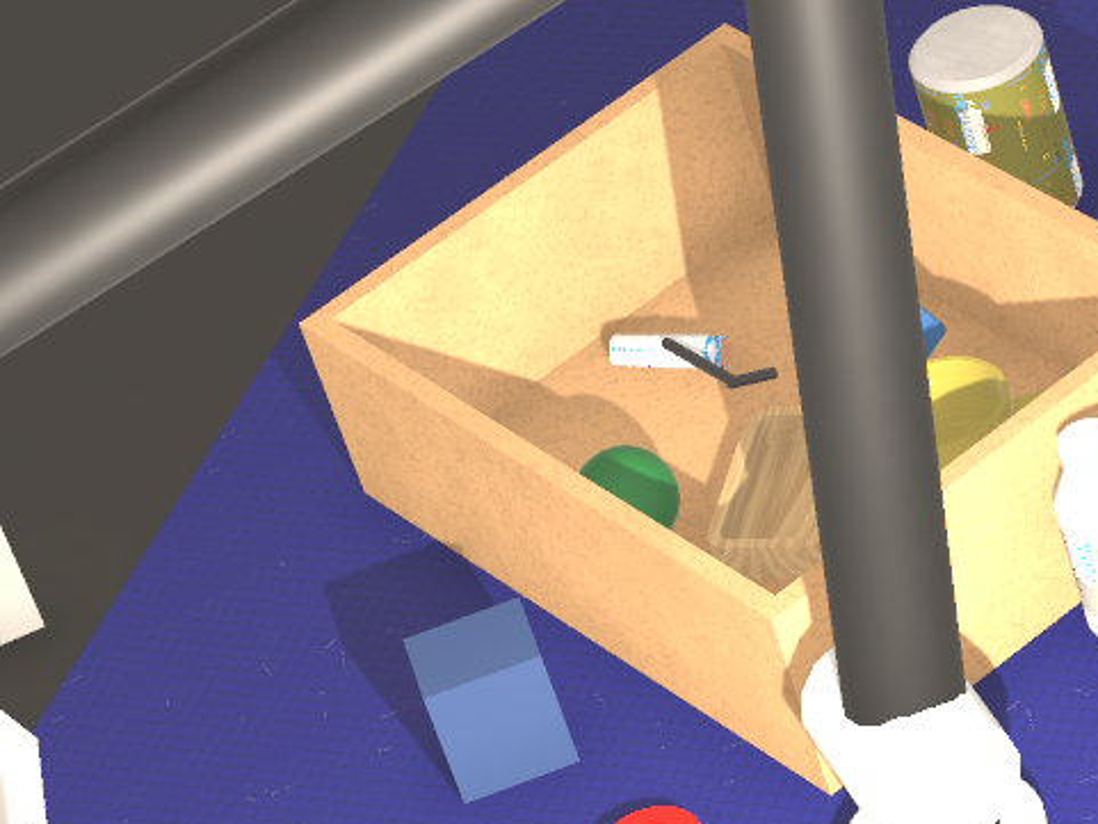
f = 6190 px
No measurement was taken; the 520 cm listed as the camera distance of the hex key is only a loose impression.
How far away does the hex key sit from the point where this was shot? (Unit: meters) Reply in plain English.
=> The camera is separated from the hex key by 3.29 m.
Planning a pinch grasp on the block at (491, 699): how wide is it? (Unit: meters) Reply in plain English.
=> The block at (491, 699) has a width of 0.06 m.
